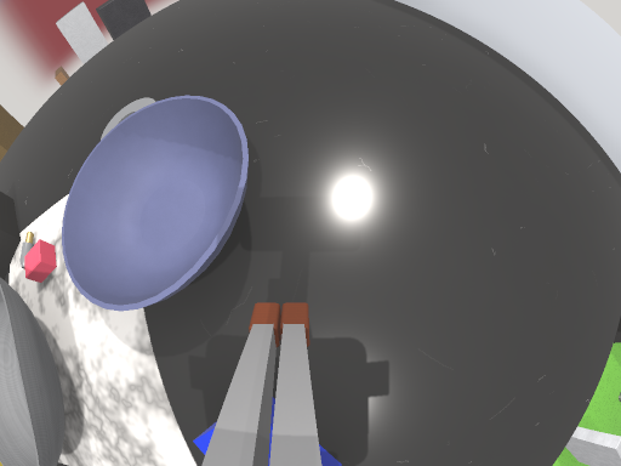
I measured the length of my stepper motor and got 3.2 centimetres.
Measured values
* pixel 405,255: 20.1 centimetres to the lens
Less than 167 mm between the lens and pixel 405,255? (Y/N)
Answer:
N
